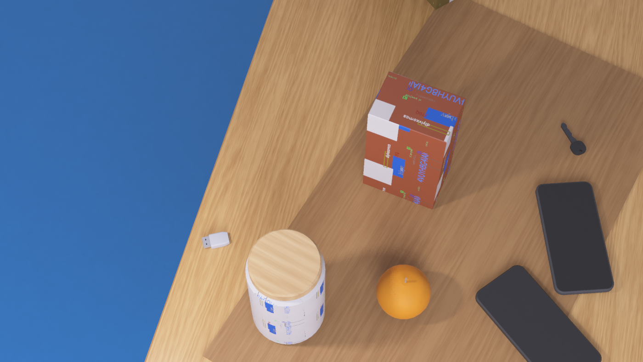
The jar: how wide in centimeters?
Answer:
About 8.3 cm
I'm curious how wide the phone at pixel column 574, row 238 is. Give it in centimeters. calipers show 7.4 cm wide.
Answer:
7.4 cm
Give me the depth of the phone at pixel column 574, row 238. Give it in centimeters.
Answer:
About 125 cm
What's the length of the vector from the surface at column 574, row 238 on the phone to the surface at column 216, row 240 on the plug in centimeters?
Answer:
About 44.4 cm
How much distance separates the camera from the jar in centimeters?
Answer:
About 107 cm
